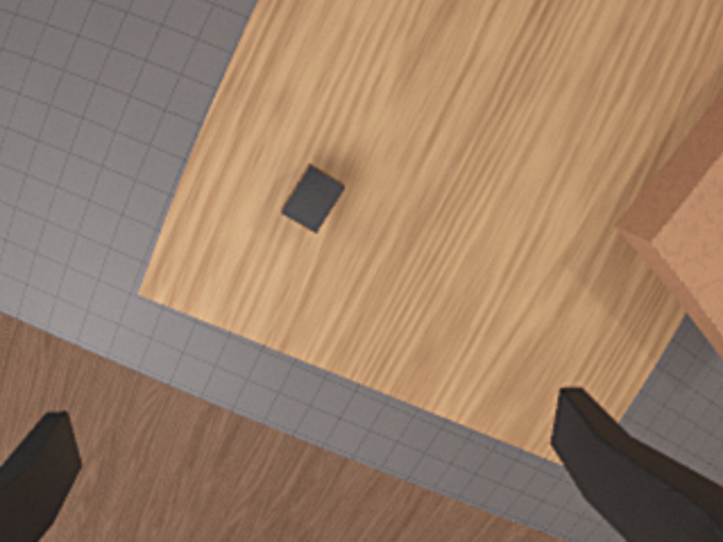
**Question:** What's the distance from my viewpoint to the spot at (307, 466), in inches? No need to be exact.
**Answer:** 46 inches

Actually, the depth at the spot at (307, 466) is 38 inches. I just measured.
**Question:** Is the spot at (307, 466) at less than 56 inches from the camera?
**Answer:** Yes

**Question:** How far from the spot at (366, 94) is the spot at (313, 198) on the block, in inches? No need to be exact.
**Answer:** 2 inches

